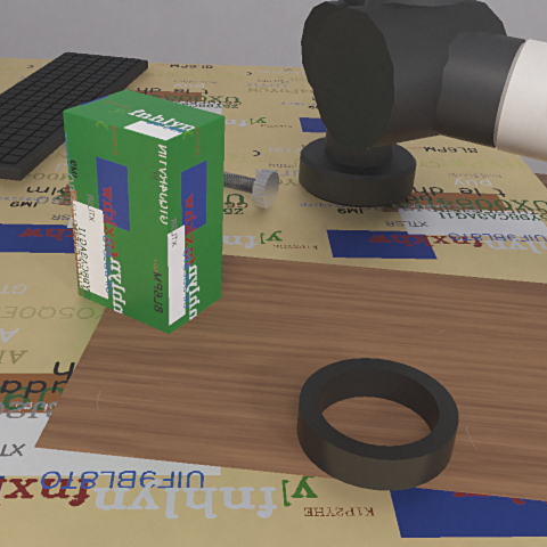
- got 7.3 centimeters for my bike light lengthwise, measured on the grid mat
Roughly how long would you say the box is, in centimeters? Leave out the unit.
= 17.1
